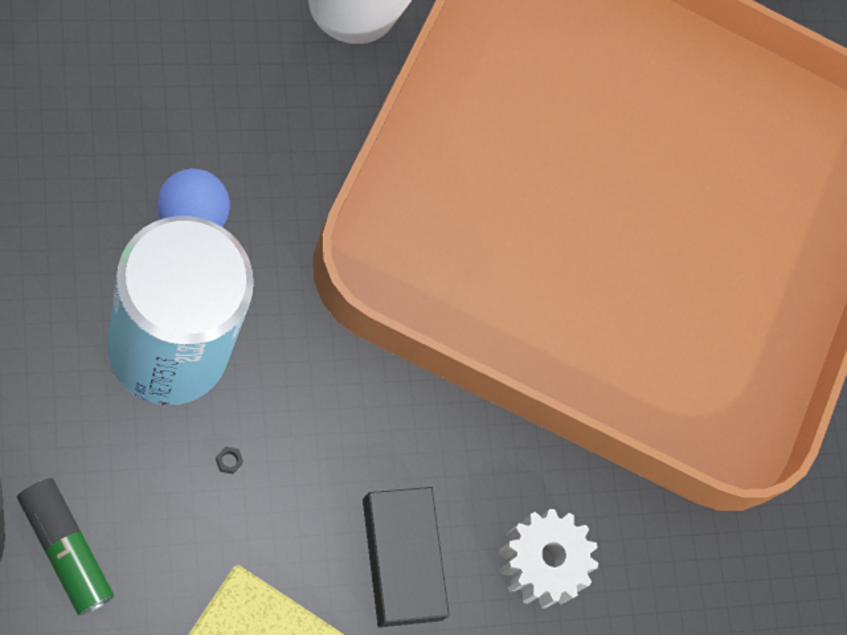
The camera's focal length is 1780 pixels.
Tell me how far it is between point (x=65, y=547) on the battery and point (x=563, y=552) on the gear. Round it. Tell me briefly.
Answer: Around 10in, point to point.
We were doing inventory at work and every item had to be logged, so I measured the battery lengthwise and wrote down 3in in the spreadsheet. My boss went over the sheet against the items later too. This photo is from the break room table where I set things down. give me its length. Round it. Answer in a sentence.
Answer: No need to estimate: it's 3in.
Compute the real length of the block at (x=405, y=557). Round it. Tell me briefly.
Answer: 3in end to end.
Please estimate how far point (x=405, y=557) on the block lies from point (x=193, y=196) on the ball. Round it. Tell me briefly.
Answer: 9in
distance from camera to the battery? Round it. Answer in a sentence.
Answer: It's 38in away.
